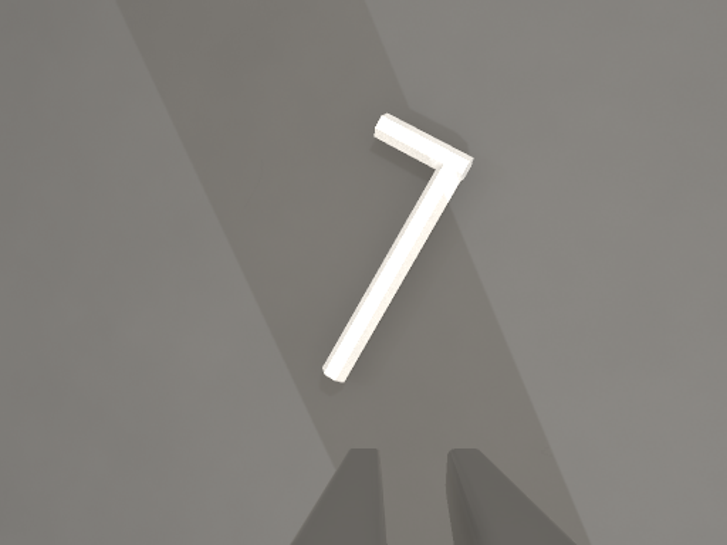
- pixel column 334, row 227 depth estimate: 21.3 centimetres
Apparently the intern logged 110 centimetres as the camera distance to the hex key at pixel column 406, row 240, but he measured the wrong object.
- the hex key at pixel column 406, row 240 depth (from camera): 19.8 centimetres
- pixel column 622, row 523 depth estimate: 18.7 centimetres
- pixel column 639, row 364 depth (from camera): 18.7 centimetres
